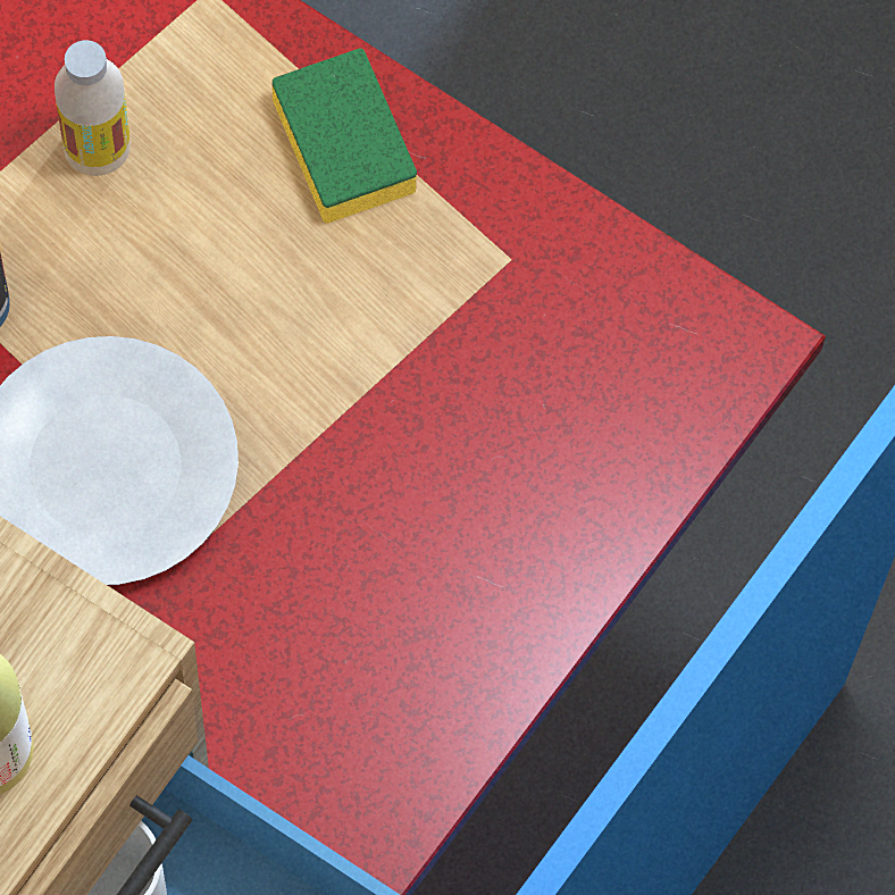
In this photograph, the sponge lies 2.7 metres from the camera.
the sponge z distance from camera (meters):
2.7
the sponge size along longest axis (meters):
0.12
